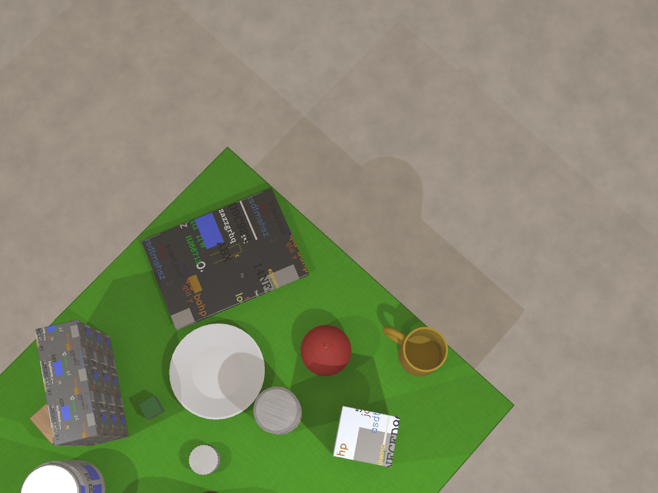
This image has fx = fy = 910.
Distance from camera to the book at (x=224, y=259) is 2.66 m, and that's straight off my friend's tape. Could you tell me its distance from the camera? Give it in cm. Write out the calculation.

Depth: about 266.0 cm (your figure)
No estimate is needed, so the answer is 266.0 cm.
